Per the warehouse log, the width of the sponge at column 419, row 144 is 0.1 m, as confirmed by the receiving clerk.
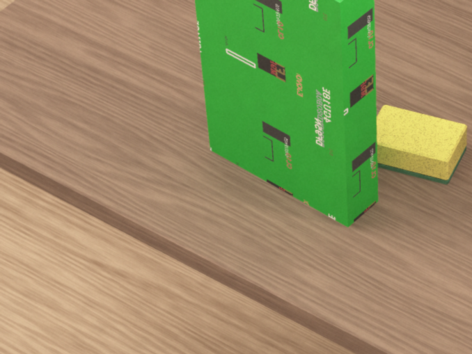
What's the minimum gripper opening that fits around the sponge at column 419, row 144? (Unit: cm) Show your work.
Physical span = 10.0 cm (your figure)
Answer: 10.0 cm
